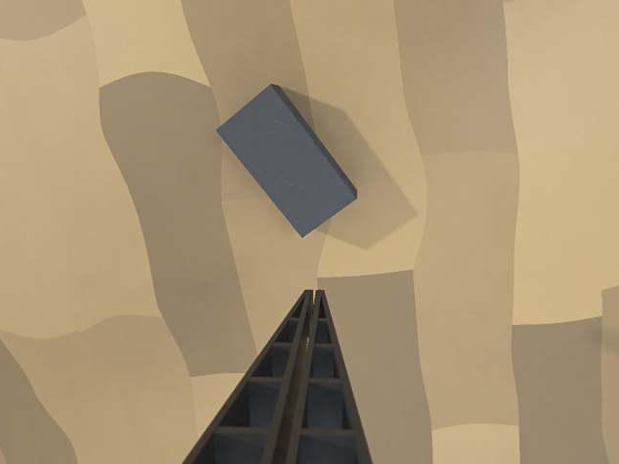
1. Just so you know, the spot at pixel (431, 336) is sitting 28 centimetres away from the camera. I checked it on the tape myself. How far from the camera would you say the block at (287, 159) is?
23 centimetres
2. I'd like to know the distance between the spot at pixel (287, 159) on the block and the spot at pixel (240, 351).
15 centimetres
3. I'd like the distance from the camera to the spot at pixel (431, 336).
28 centimetres
